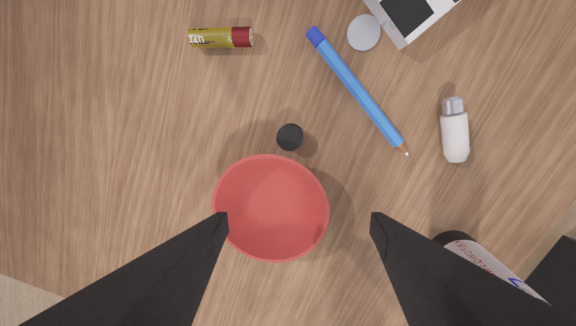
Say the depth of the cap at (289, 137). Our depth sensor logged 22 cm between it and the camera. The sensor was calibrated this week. 22 cm.
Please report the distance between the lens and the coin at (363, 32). 20.3 cm.
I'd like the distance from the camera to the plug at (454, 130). 20.1 cm.
